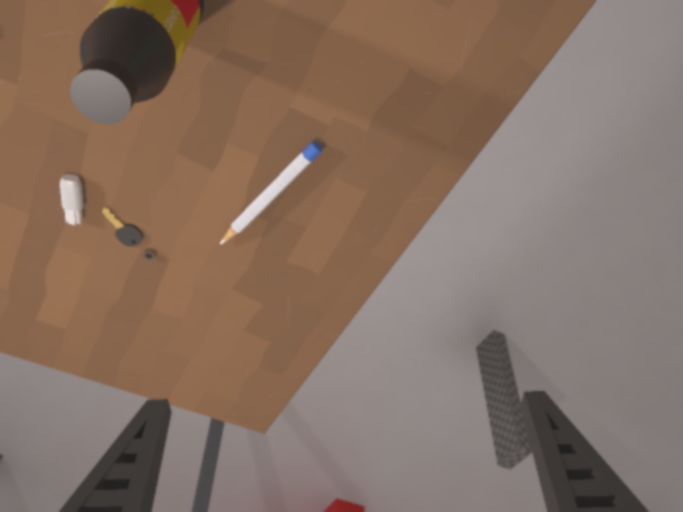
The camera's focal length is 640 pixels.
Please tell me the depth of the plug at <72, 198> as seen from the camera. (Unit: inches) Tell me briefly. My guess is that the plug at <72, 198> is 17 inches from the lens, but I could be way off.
Maybe 20.9 inches.
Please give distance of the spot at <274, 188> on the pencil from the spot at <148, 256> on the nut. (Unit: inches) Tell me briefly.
Roughly 5.7 inches.
